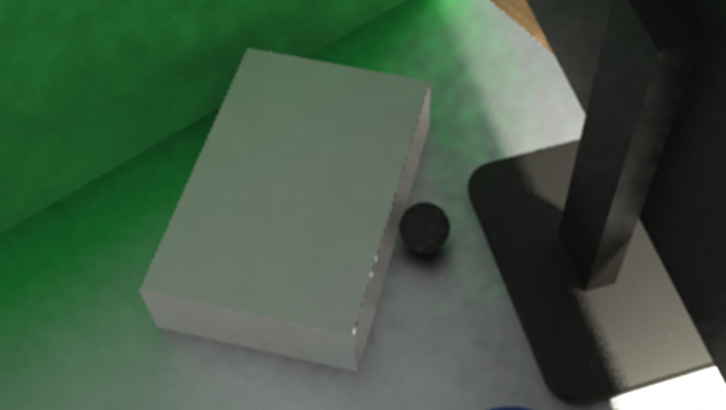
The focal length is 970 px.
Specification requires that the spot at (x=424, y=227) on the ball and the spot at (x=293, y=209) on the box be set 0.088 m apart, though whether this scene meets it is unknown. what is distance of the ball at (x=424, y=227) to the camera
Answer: 0.738 m.
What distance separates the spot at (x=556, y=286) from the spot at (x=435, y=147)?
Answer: 0.166 m.
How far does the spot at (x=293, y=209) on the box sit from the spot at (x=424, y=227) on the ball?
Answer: 0.101 m.
